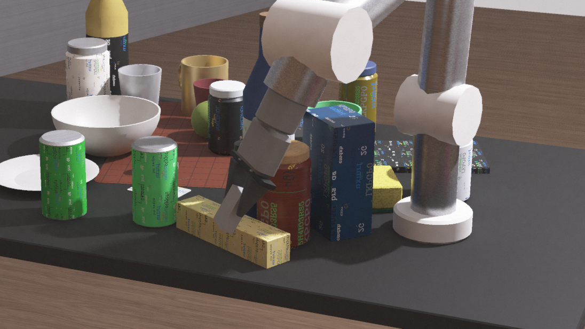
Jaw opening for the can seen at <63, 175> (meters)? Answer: 0.07m
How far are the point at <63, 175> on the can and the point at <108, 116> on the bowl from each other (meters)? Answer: 0.41m
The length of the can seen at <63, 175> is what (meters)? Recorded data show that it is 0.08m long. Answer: 0.08m
